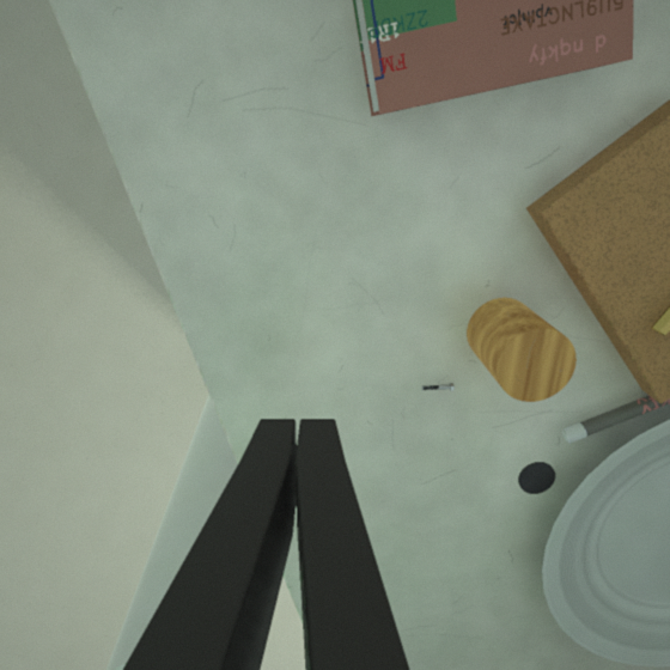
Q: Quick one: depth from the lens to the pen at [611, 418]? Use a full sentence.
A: The z-distance from the camera to the pen at [611, 418] is 13 in.
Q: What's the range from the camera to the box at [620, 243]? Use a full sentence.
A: Relative to the camera, the box at [620, 243] sits at a depth of 10.9 in.
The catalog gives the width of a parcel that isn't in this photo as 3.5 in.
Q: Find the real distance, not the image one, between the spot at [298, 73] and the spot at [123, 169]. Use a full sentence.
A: From the spot at [298, 73] to the spot at [123, 169] it is 4 in.
